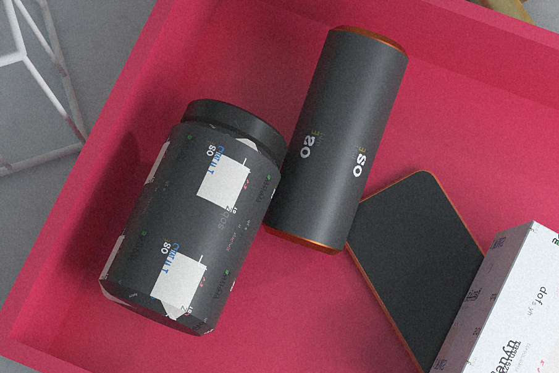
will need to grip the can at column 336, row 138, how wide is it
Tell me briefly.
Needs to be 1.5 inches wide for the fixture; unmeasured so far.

About 2 inches across.

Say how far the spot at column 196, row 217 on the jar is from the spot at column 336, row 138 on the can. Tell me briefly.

3.9 inches

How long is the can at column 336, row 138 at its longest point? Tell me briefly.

Around 5.2 inches, longest side.

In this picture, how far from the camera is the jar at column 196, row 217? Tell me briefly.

About 18 inches from the camera.

